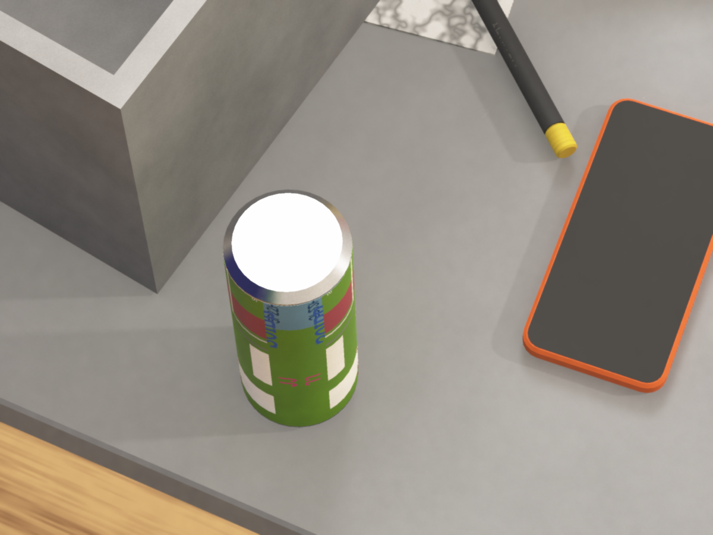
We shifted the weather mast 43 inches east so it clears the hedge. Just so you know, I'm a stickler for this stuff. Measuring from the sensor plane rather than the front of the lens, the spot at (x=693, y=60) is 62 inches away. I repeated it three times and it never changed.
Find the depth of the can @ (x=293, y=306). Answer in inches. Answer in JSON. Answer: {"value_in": 52.4}
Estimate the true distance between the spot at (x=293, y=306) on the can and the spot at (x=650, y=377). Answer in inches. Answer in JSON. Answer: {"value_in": 9.7}
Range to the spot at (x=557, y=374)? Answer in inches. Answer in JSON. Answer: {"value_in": 58.5}
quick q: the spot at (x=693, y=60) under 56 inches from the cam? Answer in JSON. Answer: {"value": false}
